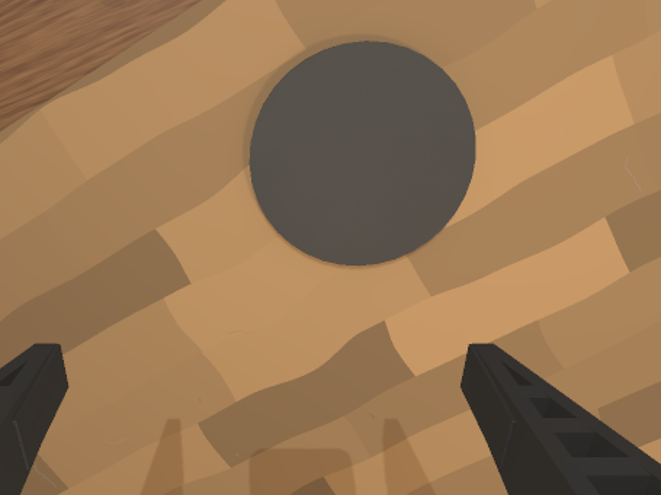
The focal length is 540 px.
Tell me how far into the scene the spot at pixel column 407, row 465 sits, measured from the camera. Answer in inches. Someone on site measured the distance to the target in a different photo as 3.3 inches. 11.2 inches
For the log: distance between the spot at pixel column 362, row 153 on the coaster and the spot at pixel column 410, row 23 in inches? 2.1 inches
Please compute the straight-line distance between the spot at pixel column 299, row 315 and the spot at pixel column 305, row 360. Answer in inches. 0.9 inches
